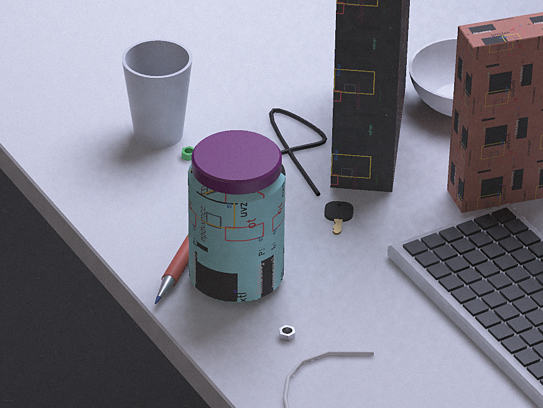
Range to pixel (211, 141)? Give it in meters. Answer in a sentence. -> In camera coordinates, pixel (211, 141) has a depth of 2.11 metres.
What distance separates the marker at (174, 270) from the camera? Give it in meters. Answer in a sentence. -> The marker at (174, 270) has a depth from the camera of 2.16 metres.
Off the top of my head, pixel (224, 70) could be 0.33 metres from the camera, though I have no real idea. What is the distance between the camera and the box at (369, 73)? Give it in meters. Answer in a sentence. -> Relative to the camera, the box at (369, 73) sits at a depth of 2.2 metres.
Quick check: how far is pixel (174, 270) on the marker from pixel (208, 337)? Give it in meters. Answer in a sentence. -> The segment joining pixel (174, 270) on the marker and pixel (208, 337) has a length of 0.08 metres.
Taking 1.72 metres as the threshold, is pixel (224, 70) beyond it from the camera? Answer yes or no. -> Yes.
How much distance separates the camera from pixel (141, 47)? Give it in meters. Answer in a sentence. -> Pixel (141, 47) is at a depth of 2.32 metres.
